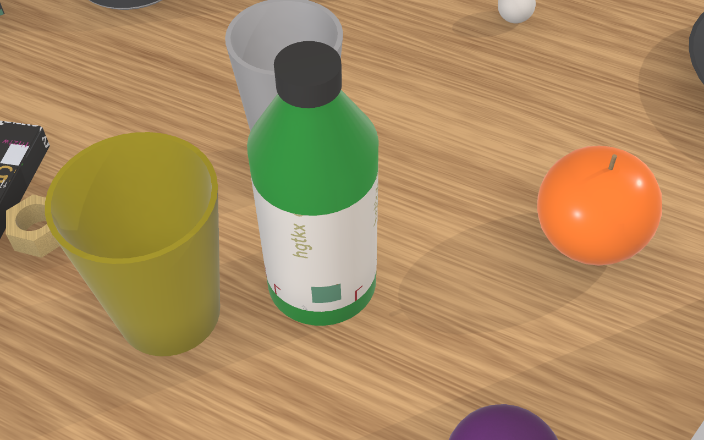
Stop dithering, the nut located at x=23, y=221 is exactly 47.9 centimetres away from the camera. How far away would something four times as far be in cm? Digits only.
191.6
